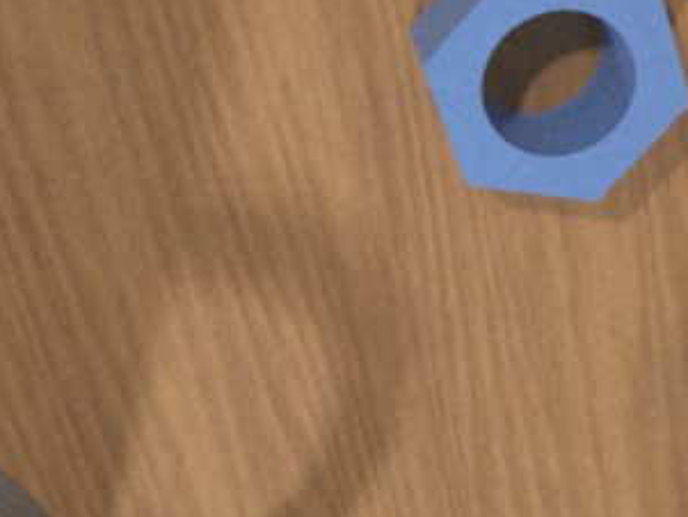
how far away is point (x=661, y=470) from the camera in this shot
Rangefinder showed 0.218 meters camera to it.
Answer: 0.218 meters.
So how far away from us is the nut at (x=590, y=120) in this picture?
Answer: Around 0.177 meters.
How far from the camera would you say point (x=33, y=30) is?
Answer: Around 0.175 meters.
